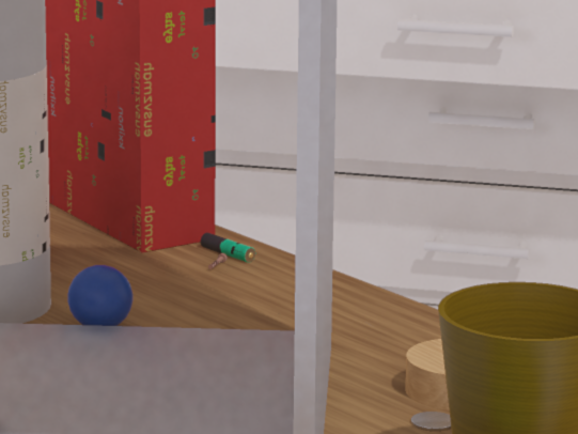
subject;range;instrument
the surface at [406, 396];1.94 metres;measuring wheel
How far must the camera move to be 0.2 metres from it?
1.74 metres
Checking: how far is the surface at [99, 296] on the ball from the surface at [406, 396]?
approx. 0.27 metres
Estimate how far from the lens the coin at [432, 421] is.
approx. 1.88 metres
